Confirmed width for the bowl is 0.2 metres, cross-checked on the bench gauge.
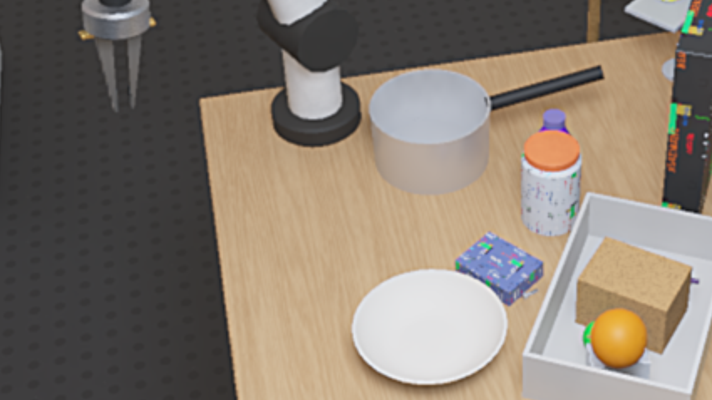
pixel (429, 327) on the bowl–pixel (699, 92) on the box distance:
0.5 metres
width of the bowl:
0.2 metres
